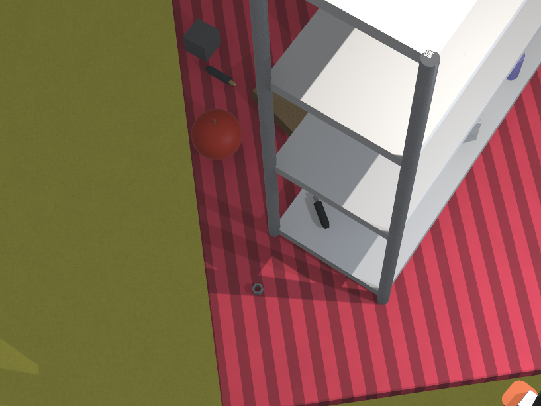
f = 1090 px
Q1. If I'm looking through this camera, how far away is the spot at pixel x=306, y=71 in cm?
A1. 107 centimetres

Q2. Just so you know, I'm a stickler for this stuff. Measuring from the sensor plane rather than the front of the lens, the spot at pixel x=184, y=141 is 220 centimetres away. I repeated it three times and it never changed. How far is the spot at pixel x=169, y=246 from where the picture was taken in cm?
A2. 211 centimetres

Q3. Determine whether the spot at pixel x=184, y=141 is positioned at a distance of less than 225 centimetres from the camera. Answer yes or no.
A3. yes

